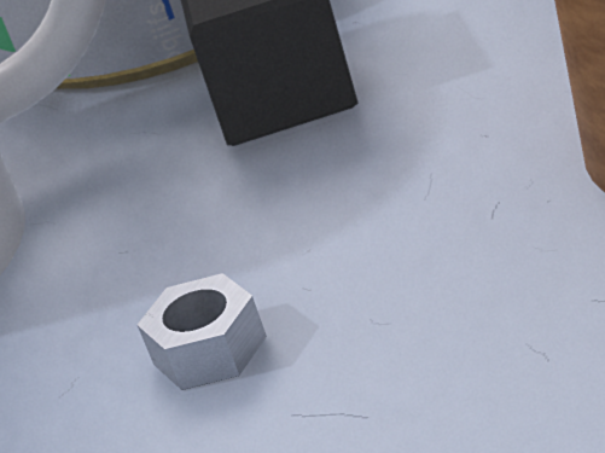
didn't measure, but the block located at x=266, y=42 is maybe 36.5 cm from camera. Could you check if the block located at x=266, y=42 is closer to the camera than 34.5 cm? Yes.
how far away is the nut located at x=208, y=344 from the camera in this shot About 22.5 cm.
